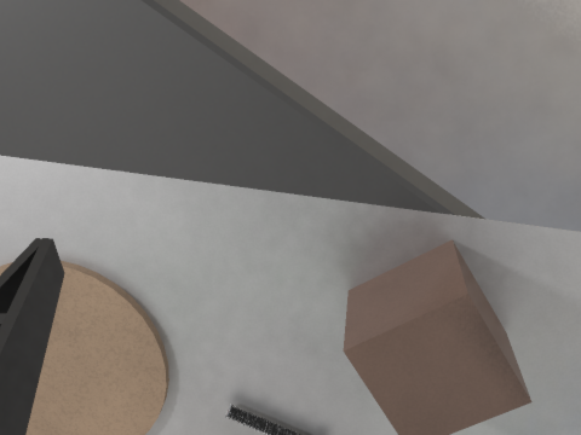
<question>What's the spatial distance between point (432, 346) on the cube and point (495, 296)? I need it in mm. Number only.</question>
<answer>48</answer>
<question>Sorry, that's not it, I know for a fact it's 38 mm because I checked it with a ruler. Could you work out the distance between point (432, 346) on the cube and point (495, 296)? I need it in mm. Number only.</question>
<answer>38</answer>
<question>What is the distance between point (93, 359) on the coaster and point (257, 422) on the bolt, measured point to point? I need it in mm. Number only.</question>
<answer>54</answer>
